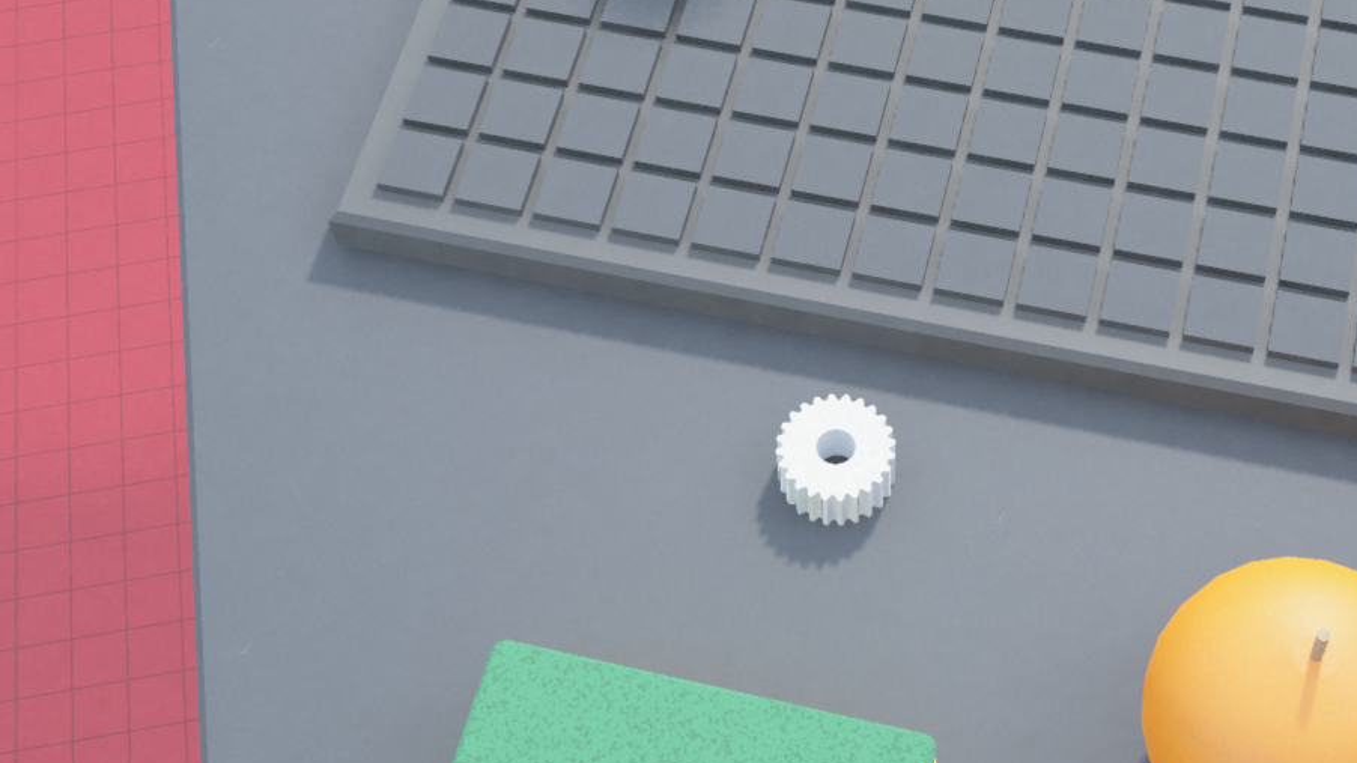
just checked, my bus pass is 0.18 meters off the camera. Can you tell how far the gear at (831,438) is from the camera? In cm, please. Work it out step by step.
Actual size ≈ 2.5 cm
Opposite edges: (778, 459), (894, 459)
Size in the image = 894 - 778 = 116 px
Focal length ≈ 2490 px
Depth = focal length × actual size / size in the image = 2490 × 2.5 / 116 = 53.7 cm
